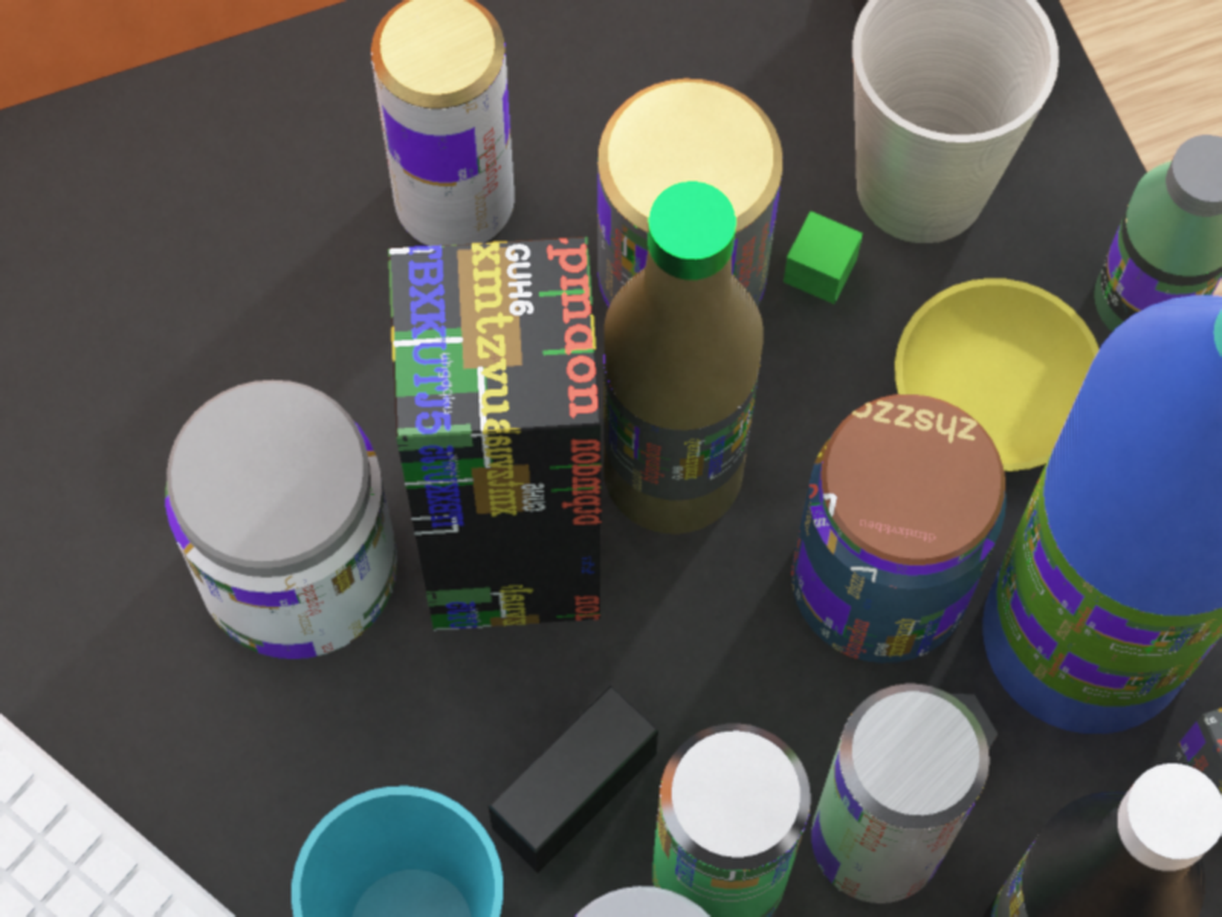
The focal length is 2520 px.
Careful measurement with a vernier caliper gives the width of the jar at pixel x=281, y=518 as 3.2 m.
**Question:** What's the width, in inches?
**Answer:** It looks closer to 3.2 in, so I'd double-check that 3.2 m.

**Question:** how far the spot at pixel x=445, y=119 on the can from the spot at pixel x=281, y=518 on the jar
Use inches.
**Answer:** approximately 6.9 in

